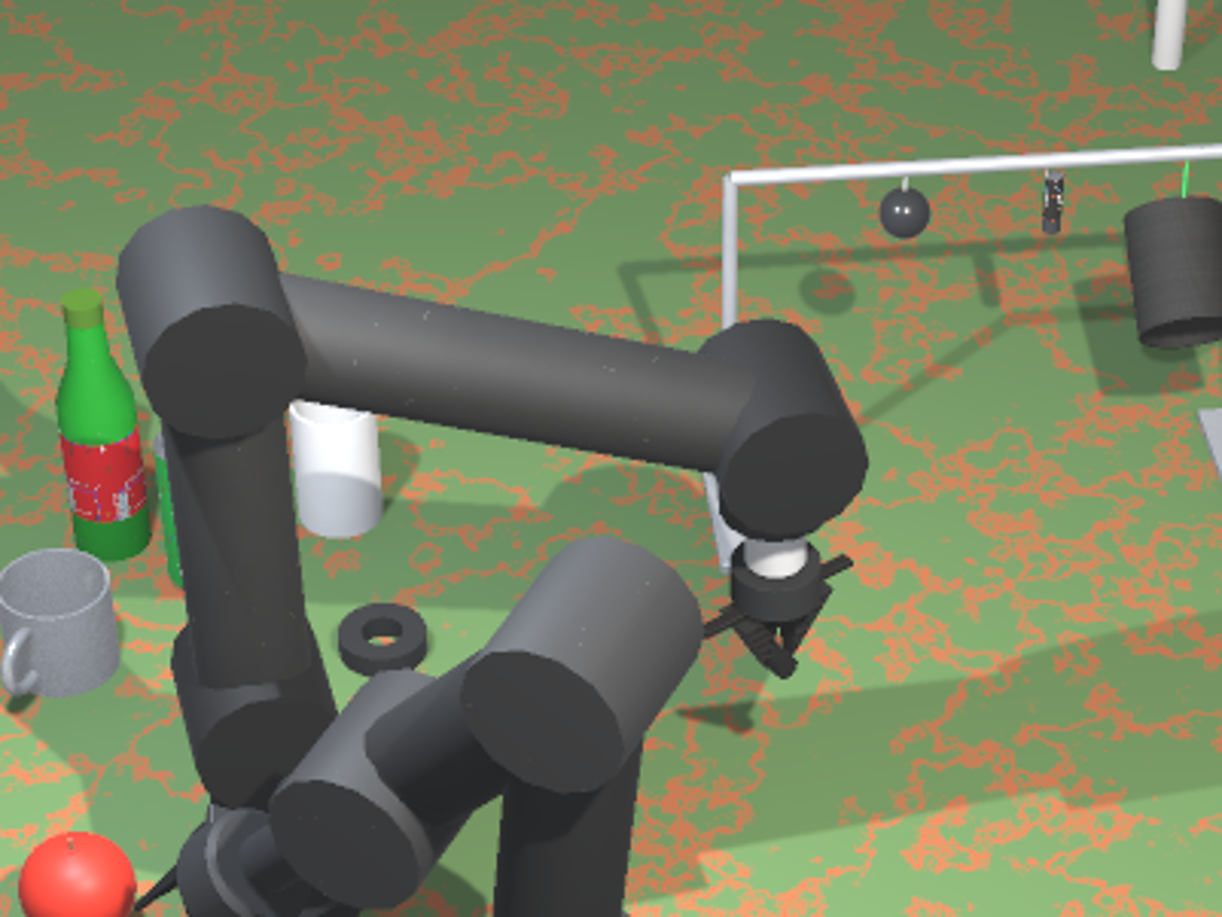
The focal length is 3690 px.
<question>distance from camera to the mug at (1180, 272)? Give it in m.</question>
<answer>Roughly 2.85 m</answer>
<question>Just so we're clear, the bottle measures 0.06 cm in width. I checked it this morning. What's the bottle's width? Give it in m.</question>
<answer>It looks closer to 0.06 m, so I'd double-check that 0.06 cm.</answer>
